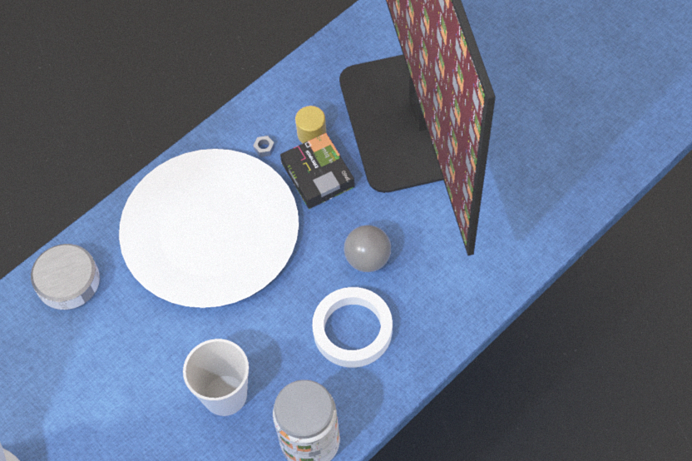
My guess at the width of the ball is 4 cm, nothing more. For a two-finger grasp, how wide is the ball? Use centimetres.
about 6 cm
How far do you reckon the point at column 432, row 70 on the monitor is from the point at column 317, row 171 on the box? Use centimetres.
about 30 cm
